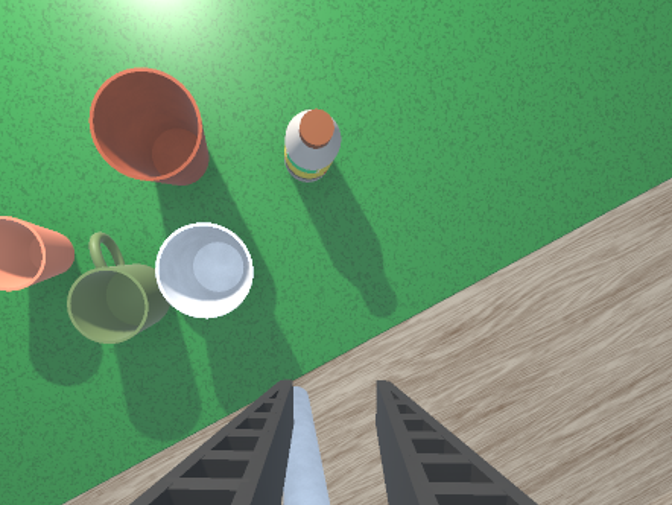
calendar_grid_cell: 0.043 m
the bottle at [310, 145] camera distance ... 0.36 m
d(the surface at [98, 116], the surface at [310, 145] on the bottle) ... 0.182 m
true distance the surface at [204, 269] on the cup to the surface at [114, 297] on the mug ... 0.106 m
